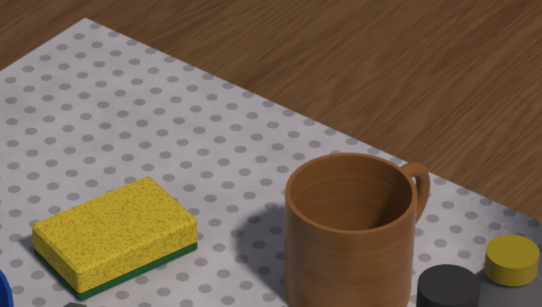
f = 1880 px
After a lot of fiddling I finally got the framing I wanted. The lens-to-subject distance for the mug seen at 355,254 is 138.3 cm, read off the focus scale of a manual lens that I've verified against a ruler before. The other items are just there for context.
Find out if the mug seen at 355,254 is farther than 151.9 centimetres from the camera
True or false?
False.
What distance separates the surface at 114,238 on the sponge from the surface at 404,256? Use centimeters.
22.9 centimetres.
